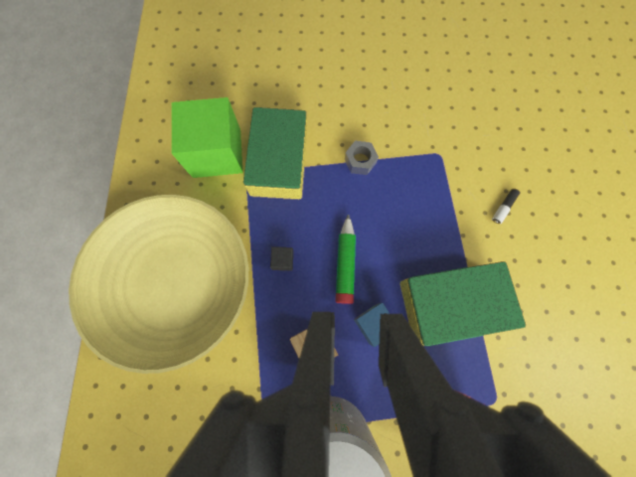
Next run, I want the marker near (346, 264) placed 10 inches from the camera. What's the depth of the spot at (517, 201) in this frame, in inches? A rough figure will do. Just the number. 14
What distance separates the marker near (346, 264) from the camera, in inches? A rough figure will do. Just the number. 13
